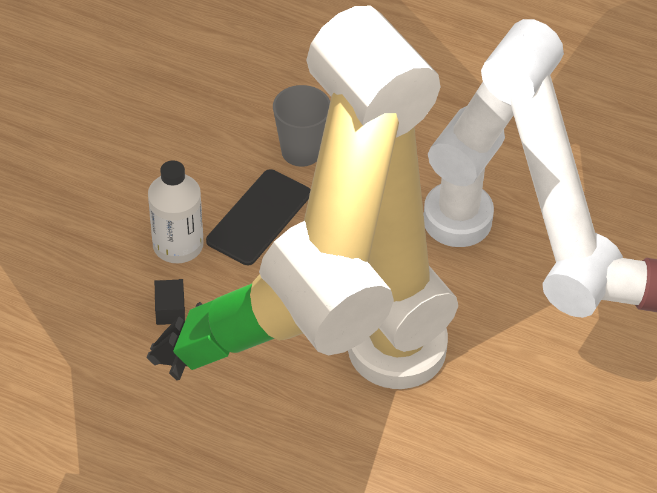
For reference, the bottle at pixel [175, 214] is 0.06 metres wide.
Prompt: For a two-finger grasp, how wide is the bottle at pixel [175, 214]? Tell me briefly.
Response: Edge to edge, the bottle at pixel [175, 214] spans 0.06 metres.

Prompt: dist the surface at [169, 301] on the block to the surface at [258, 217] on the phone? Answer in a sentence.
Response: The direct distance between the surface at [169, 301] on the block and the surface at [258, 217] on the phone works out to 0.18 metres.

